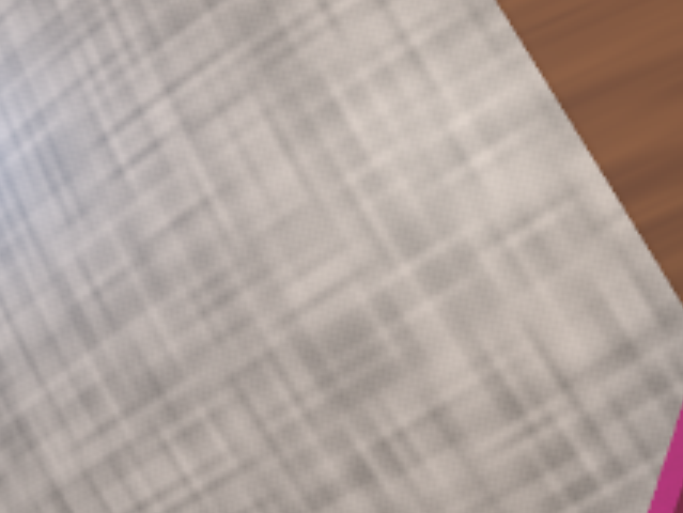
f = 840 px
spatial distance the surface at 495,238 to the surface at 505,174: 12 mm
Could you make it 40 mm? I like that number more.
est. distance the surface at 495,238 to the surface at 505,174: 12 mm
